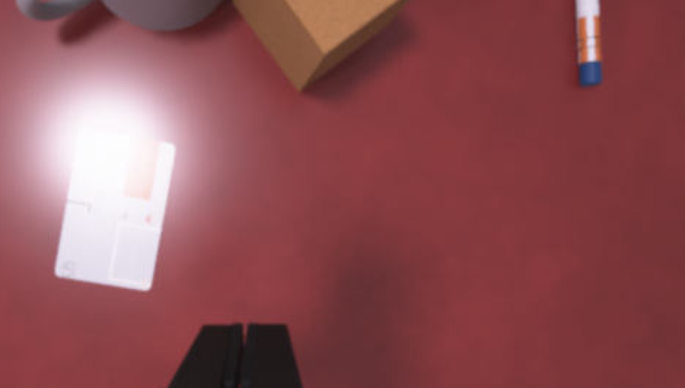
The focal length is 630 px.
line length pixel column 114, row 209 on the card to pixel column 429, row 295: 20 centimetres
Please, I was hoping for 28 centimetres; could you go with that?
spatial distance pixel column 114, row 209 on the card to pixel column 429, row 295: 20 centimetres
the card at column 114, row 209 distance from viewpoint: 35 centimetres
